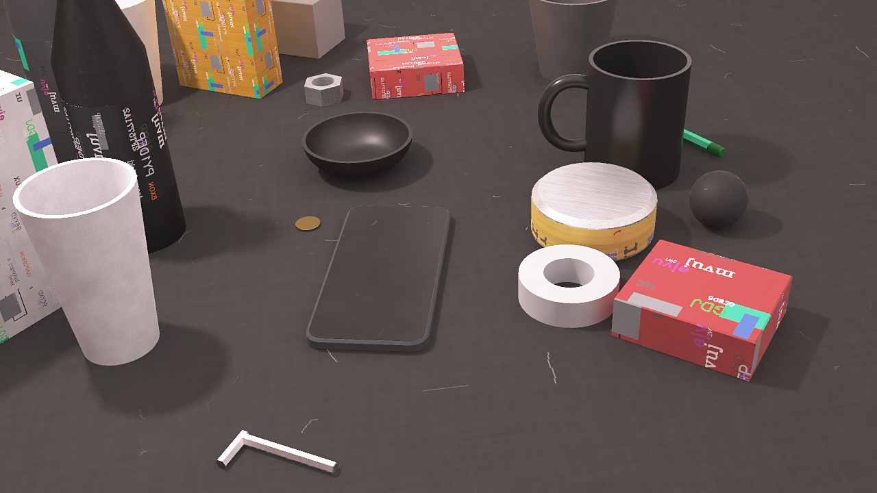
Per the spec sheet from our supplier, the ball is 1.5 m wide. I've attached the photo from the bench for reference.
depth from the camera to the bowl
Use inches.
30.9 inches.
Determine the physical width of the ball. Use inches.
About 1.5 inches, going by the photo. Is 1.5 m a typo?
